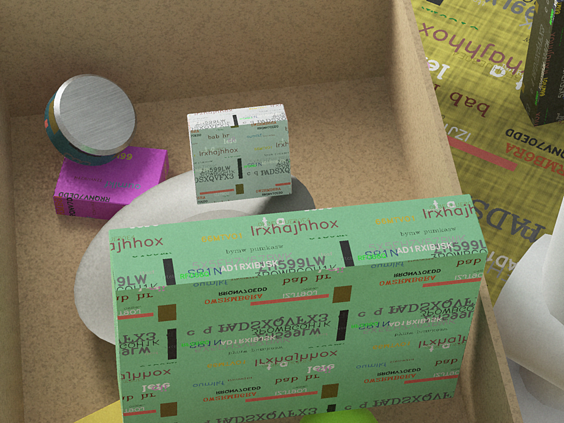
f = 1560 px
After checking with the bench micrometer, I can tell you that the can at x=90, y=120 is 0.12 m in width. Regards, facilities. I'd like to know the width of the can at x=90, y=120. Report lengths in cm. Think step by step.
Real size = 12.0 cm (your figure)
Answer: 12.0 cm
